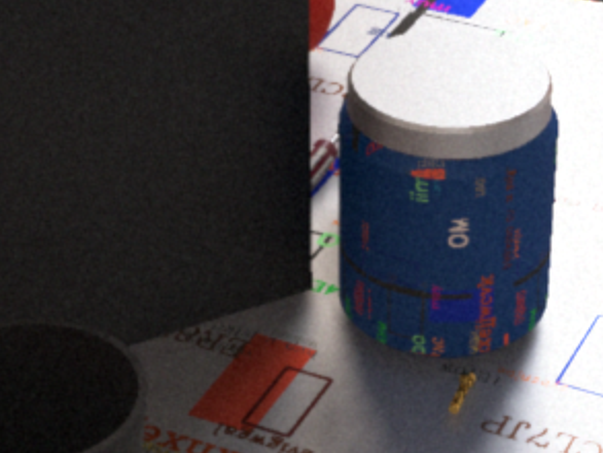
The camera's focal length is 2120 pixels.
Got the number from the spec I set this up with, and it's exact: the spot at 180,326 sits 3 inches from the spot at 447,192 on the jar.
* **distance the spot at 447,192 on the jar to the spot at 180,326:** 3 inches
